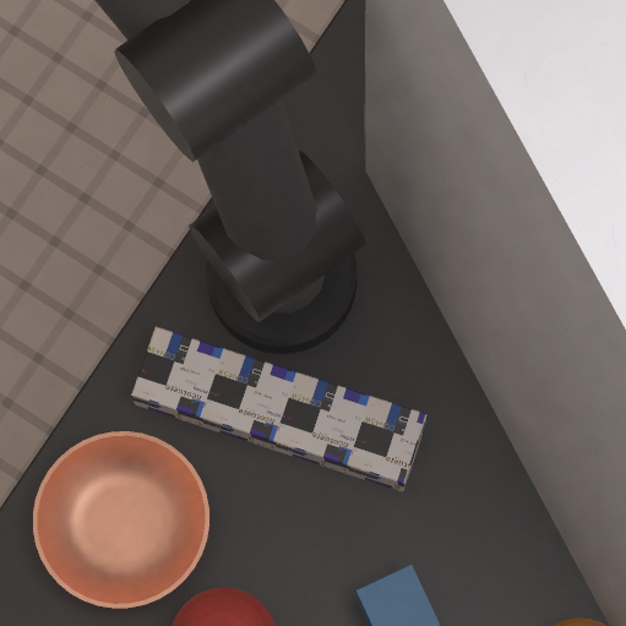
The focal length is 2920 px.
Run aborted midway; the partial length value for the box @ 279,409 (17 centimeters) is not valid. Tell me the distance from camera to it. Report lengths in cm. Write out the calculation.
Physical size: about 19.2 cm
Endpoints: (142, 364), (415, 453)
Size in the image = sqrt((415 - 142)^2 + (453 - 364)^2) = 287 px
Depth = focal length * physical size / size in the image = 2920 * 19.2 / 287 = 195.3 cm
